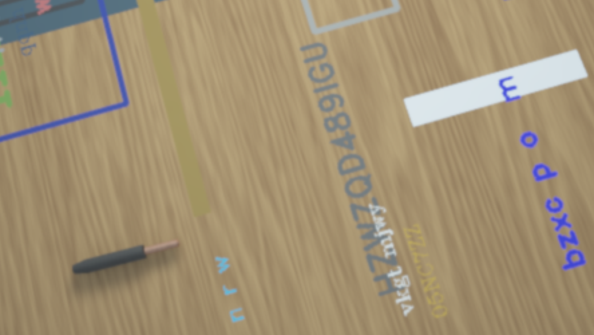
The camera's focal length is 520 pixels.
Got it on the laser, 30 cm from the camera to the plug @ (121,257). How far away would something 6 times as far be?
180 cm
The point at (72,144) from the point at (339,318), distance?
19.6 cm
